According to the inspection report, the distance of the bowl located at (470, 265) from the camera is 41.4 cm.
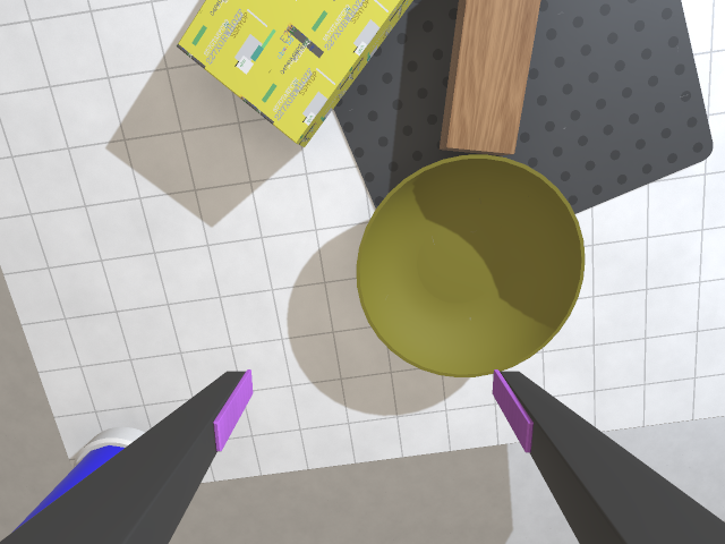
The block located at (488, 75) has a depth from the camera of 34.6 cm.
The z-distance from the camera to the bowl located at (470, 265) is 41.4 cm.
